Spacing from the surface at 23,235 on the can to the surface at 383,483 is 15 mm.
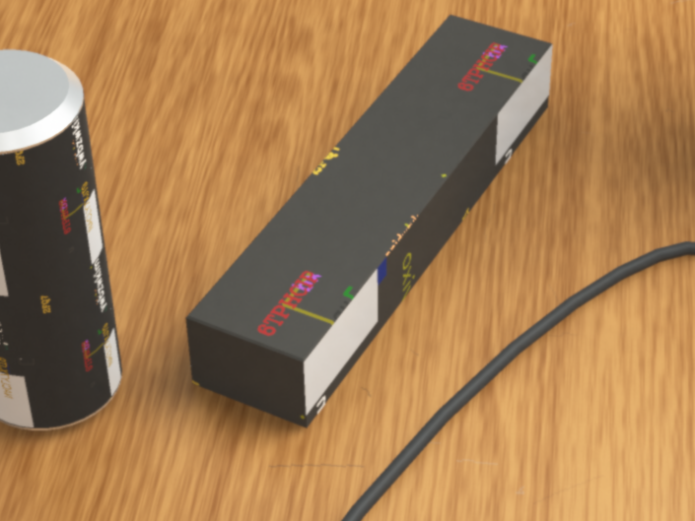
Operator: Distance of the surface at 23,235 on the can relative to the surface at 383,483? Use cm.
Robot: That 15 mm doesn't fit this picture. I'd estimate 14.9 centimetres.
